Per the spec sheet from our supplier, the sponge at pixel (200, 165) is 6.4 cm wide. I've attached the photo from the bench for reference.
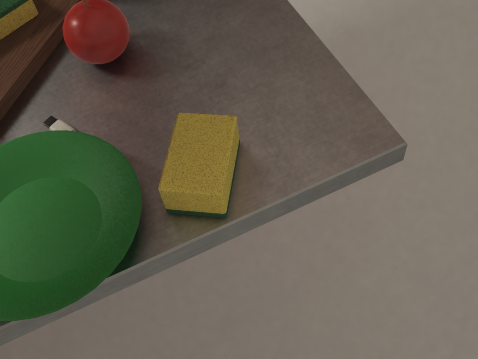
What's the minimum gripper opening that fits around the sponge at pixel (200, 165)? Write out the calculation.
Real size ≈ 6.4 cm (your figure)
So the width is 6.4 cm.
